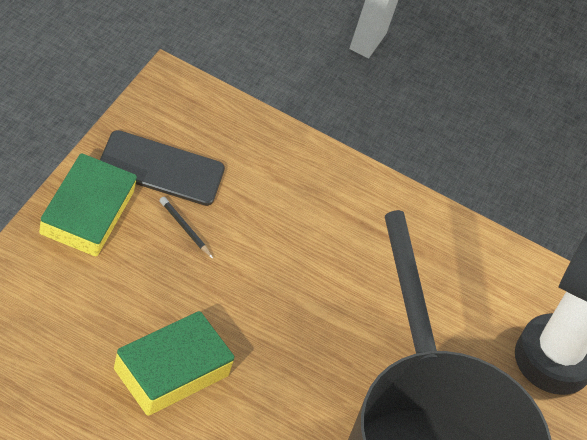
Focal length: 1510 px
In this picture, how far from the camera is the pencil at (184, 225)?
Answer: About 1.75 meters.
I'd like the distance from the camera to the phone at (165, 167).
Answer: About 1.8 meters.
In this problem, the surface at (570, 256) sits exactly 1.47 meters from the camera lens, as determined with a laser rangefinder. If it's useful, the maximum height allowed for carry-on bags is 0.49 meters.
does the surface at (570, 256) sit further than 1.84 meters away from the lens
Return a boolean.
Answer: False
